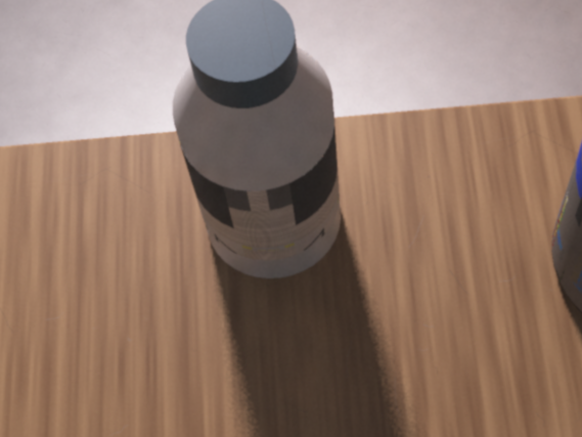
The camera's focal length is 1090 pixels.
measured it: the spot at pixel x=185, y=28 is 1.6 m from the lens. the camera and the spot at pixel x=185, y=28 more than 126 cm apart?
Yep.
